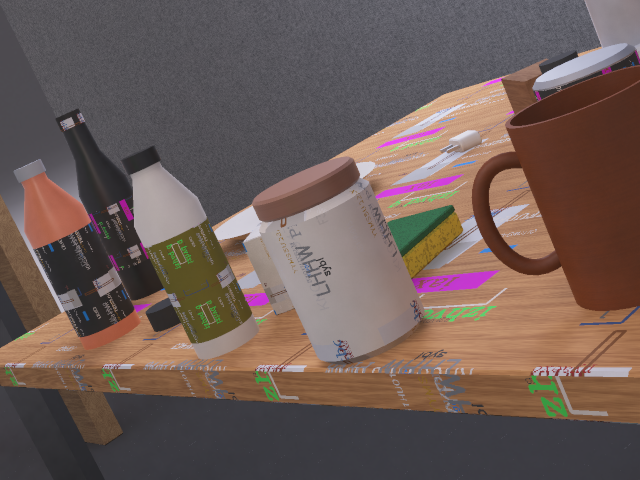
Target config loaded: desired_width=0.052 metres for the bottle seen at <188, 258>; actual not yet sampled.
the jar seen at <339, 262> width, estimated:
0.077 metres
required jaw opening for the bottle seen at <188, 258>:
0.055 metres
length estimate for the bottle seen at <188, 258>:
0.174 metres
